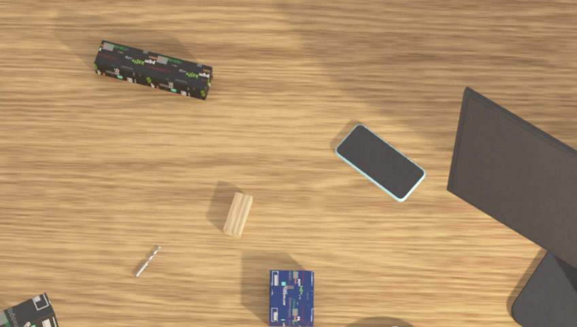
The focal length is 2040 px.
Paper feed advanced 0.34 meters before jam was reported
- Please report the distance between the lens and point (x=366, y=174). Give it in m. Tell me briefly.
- About 3.34 meters from the camera.
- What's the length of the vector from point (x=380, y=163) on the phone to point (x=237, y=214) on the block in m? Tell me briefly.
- Straight line: 0.25 meters.
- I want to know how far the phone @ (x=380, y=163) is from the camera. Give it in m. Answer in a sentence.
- It's roughly 3.35 meters from the lens.
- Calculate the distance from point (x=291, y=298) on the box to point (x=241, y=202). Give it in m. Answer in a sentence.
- They're about 0.19 meters apart.
